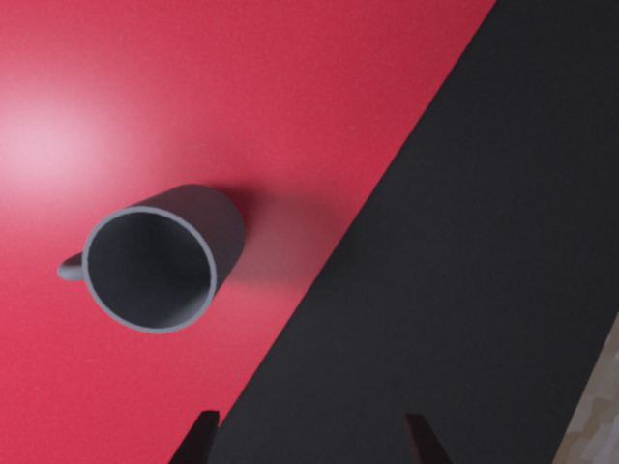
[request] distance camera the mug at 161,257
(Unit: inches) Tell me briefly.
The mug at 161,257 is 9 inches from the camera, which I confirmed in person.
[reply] I'll go with the given 9 inches.
